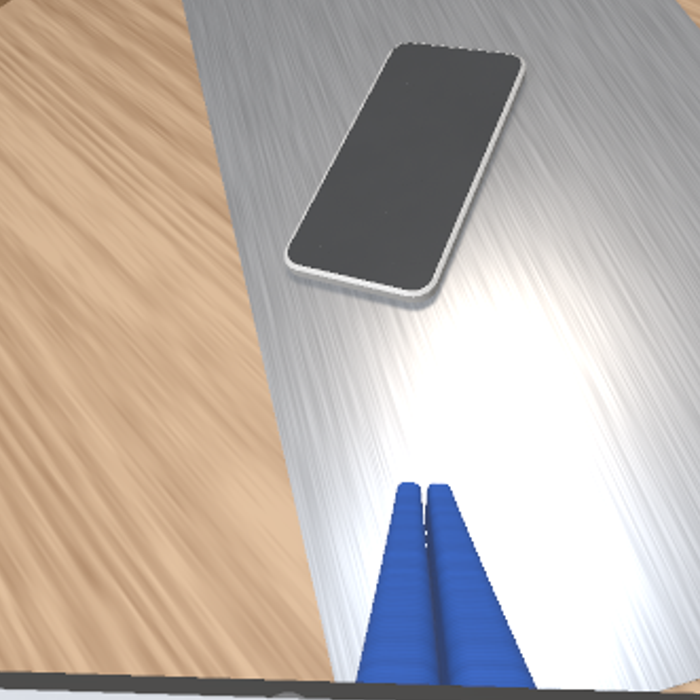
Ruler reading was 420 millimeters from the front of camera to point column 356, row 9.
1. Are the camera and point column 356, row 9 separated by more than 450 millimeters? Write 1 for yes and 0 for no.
0
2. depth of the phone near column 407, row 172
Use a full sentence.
The distance between the lens and the phone near column 407, row 172 is 346 millimeters.
